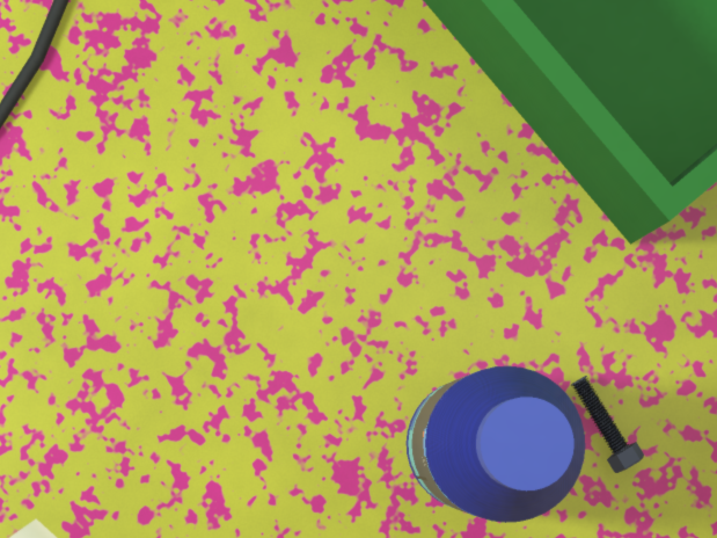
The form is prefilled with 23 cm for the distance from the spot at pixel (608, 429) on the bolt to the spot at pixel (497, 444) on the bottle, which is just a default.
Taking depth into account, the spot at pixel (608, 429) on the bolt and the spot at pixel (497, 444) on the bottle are 17 cm apart.
